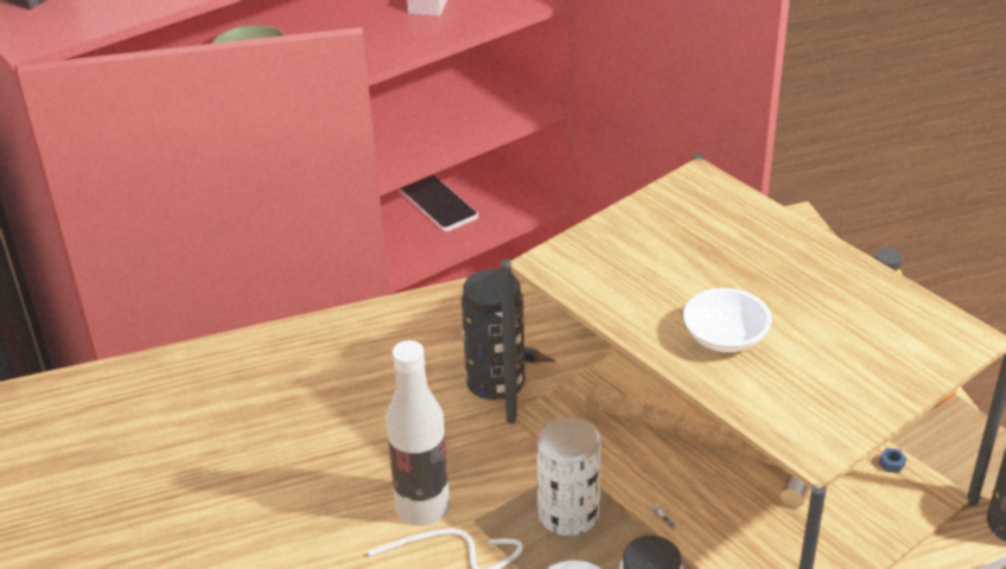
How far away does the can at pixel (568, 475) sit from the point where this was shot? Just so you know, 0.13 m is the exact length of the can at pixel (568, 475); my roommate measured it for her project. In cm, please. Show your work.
Actual span = 13.0 cm (your figure)
Opposite edges: (568, 417), (568, 535)
Span in the image = 535 - 417 = 118 px
Focal length ≈ 1460 px
Depth = focal length * actual span / span in the image = 1460 * 13.0 / 118 = 160.8 cm
